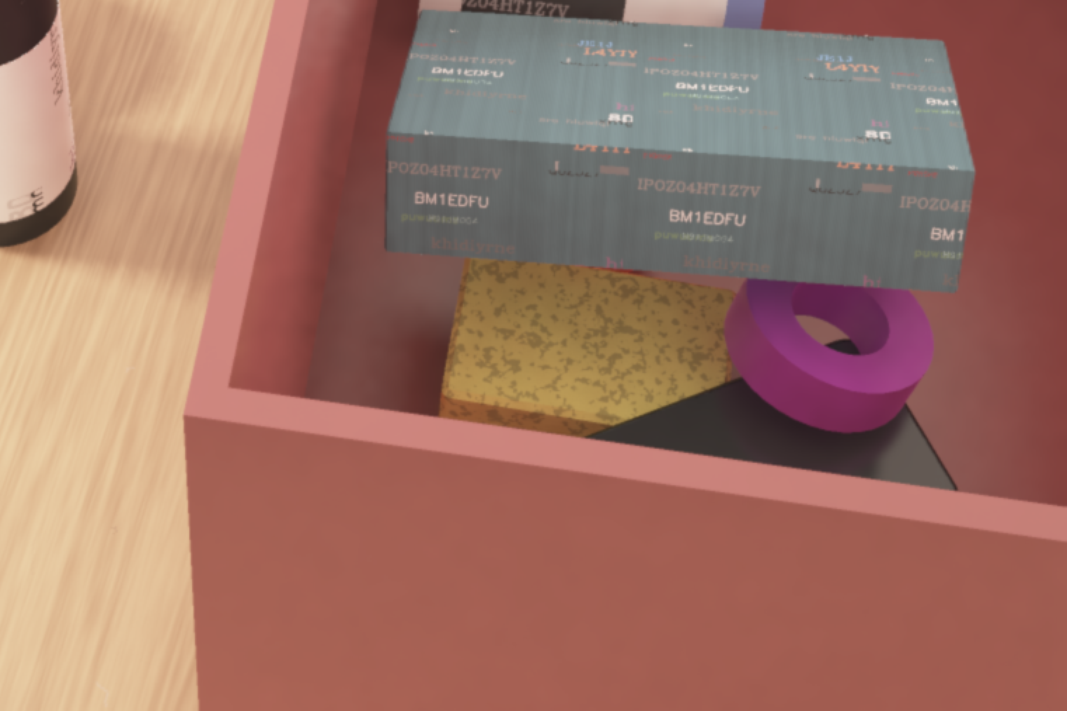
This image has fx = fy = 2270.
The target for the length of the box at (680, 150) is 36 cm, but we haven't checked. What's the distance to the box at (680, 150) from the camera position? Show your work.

Actual size ≈ 16.6 cm
Edge pixels: (389, 126), (974, 168)
Size in pixels = √((974 - 389)² + (168 - 126)²) = 587 px
Distance = focal length · actual size / size in pixels = 2270 · 16.6 / 587 = 64.2 cm
